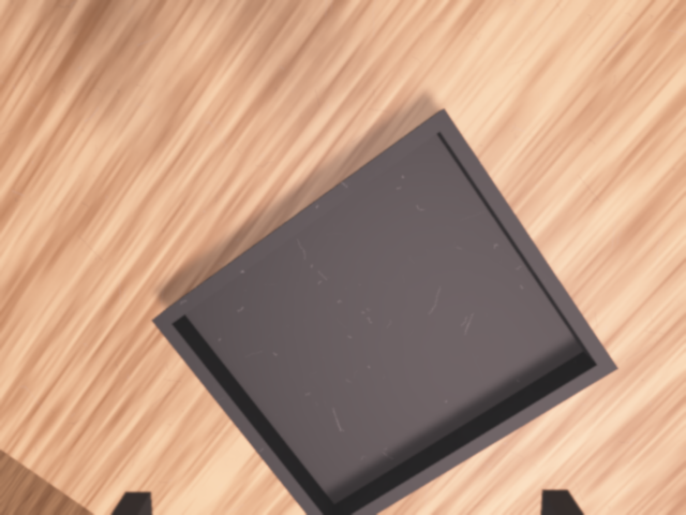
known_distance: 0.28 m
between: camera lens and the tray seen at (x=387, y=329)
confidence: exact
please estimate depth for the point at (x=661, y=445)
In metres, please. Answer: 0.288
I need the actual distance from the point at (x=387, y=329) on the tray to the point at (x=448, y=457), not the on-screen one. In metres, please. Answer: 0.068
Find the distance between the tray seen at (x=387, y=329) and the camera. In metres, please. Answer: 0.28
